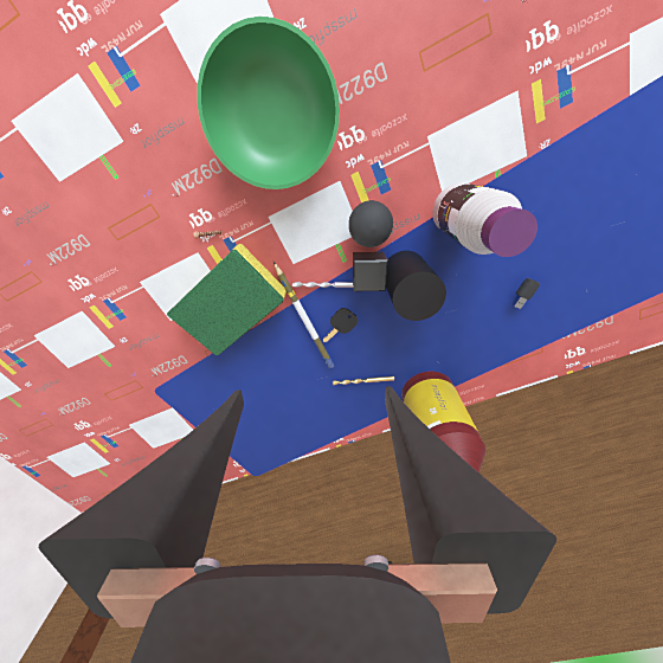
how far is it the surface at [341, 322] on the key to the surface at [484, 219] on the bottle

I'd say 7 in.

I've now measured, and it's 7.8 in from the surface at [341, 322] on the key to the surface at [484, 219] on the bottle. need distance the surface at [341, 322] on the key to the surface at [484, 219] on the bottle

Straight line: 7.8 in.

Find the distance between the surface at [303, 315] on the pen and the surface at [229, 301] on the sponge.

I get 3.4 in.

